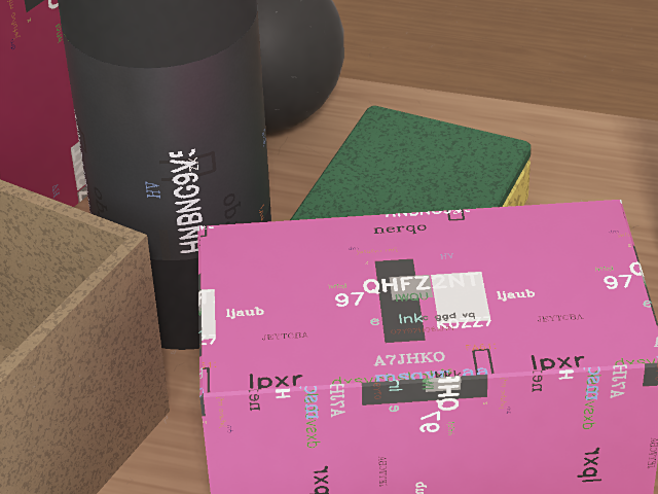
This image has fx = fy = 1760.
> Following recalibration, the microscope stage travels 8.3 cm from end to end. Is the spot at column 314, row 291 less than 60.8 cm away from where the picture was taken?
yep
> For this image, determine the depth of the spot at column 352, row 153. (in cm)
62.7 cm
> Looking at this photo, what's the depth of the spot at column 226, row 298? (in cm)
50.2 cm
